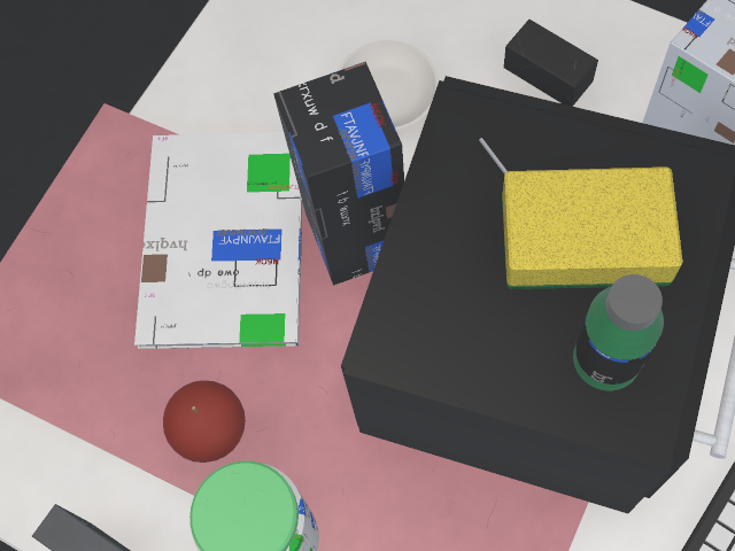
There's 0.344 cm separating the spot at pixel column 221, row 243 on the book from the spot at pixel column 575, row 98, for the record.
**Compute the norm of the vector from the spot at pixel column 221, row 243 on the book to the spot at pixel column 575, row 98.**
About 0.344 m, going by the photo. Is 0.344 cm a typo?

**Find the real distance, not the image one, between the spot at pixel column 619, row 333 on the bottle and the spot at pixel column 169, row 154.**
about 0.495 m

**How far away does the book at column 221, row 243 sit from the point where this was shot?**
about 0.928 m

